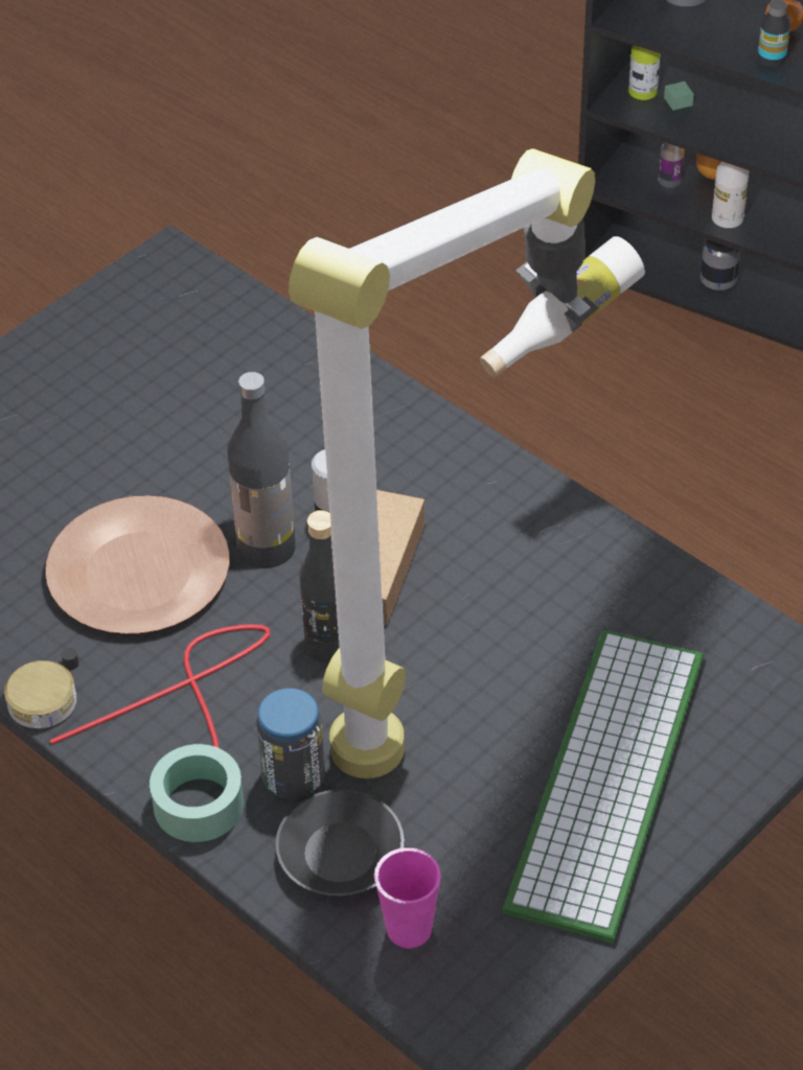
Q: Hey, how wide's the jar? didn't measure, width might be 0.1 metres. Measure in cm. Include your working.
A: Depth: about 269.2 cm
Opposite edges: (259, 746), (322, 741)
Apparent size = sqrt((322 - 259)^2 + (746 - 741)^2) = 63 px
Focal length: about 2310 px
True size = depth * apparent size / focal length = 269.2 * 63 / 2310 = 7.3 cm
